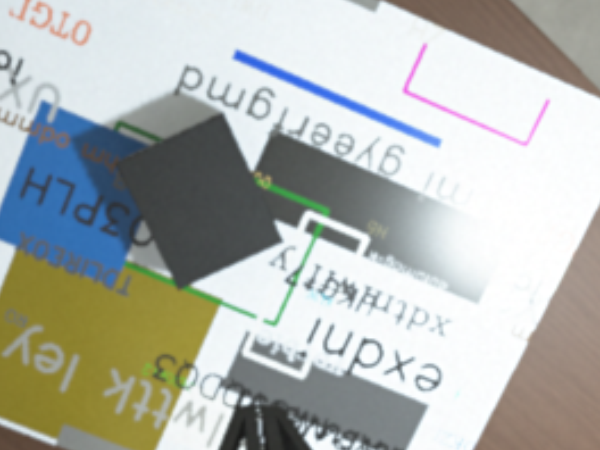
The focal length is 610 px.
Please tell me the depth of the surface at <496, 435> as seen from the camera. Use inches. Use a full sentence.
Along the camera's viewing axis, the surface at <496, 435> is 16 inches out.
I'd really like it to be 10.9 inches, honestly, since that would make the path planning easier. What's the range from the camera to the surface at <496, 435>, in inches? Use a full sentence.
The z-distance from the camera to the surface at <496, 435> is 16 inches.
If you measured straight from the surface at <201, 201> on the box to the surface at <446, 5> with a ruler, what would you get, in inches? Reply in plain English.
Straight-line distance, the surface at <201, 201> on the box to the surface at <446, 5>: 6.9 inches.
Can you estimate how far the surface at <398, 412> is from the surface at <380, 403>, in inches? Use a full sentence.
The surface at <380, 403> and the surface at <398, 412> are 0.5 inches apart.
